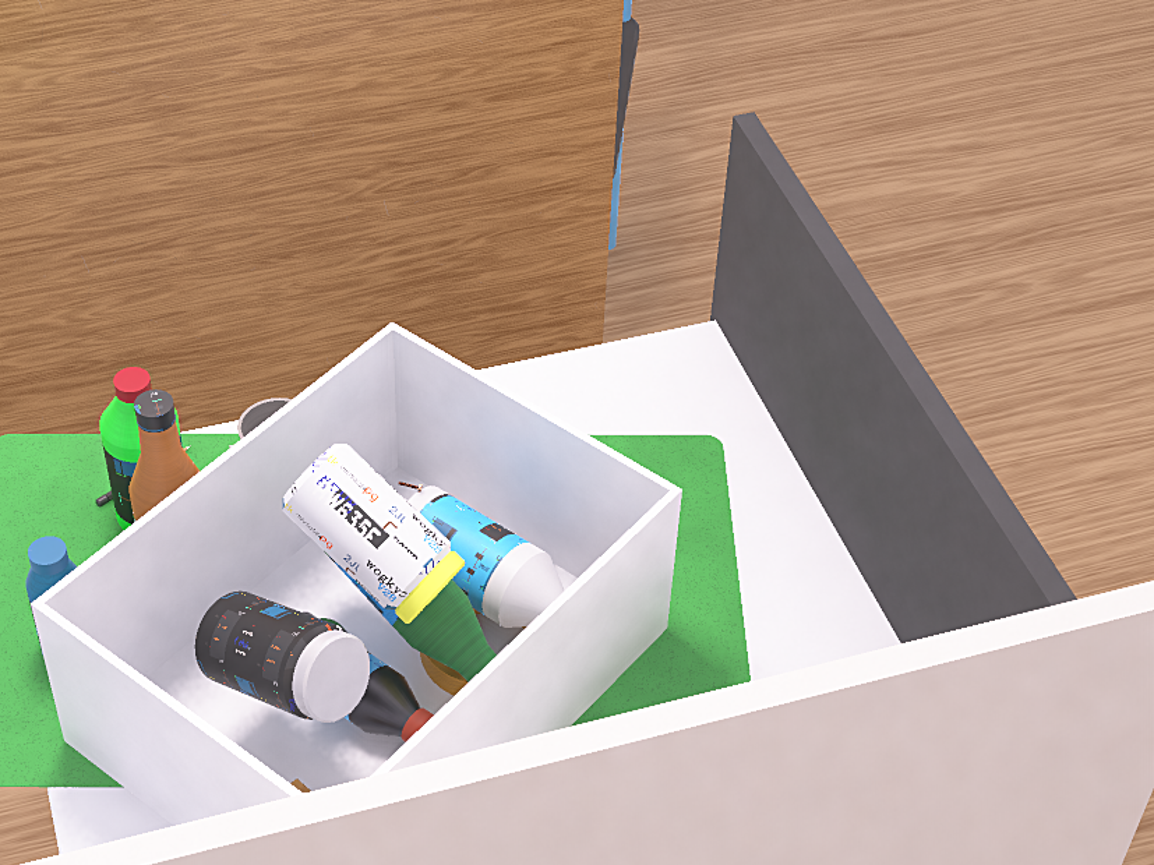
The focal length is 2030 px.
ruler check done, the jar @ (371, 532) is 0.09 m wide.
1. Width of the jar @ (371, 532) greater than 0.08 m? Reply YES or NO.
YES.
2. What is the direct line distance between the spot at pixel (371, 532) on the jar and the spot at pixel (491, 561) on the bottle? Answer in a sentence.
I get 0.18 m.
